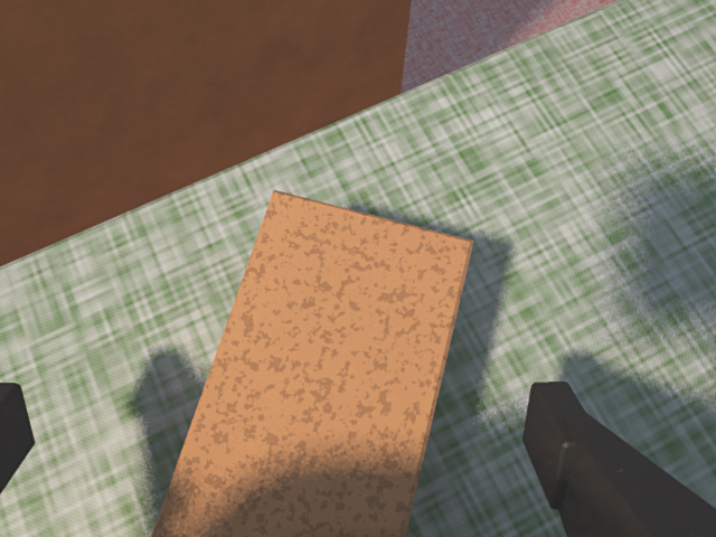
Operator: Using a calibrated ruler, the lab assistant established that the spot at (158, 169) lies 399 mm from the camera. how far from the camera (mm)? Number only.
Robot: 399
